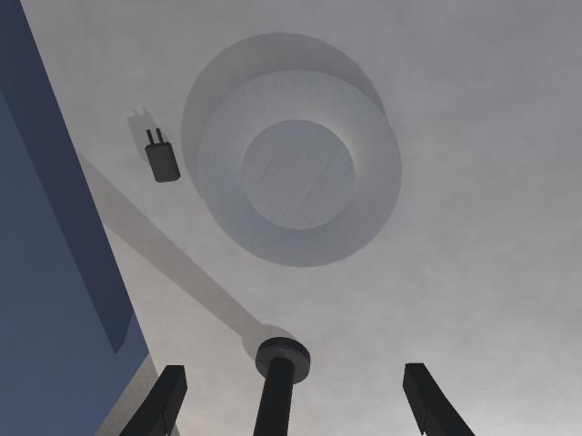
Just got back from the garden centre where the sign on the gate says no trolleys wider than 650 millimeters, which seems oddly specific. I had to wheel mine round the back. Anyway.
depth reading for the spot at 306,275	458 millimeters
